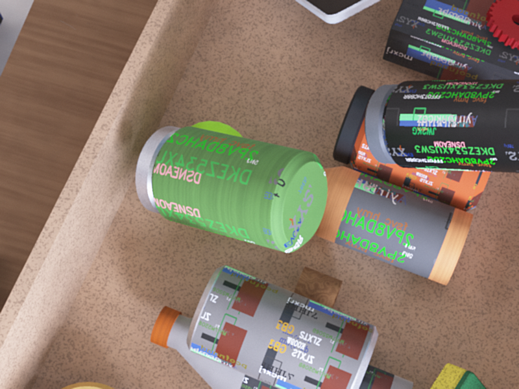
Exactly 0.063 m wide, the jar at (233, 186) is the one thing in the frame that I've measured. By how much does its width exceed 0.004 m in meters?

That comes to 0.059 m.

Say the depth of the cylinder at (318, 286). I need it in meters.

Measured from the camera, the cylinder at (318, 286) is 0.73 m away.

